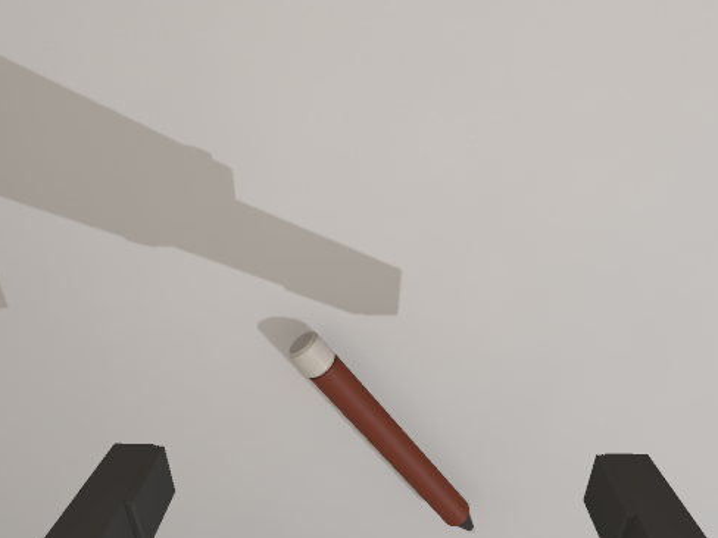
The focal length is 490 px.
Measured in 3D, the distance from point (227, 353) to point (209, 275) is 0.028m.
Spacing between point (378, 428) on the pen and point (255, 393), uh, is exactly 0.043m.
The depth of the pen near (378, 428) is 0.153m.
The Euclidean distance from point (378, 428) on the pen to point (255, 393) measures 0.043m.
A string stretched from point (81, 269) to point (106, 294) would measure 0.01m.
